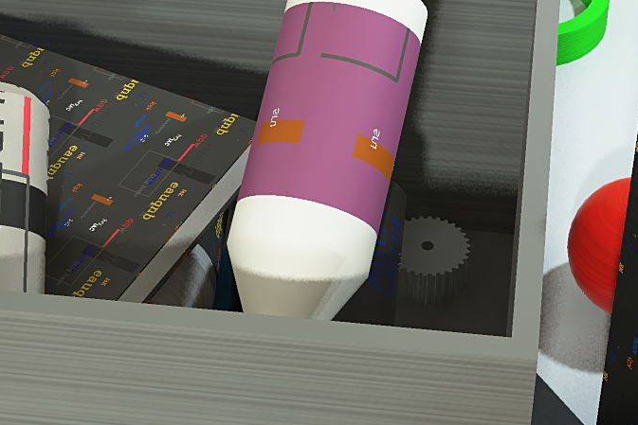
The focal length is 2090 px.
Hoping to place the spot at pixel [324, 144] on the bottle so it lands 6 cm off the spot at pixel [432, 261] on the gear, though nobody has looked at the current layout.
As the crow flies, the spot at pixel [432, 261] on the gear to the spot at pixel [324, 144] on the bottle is 24 cm.
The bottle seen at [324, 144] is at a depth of 86 cm.
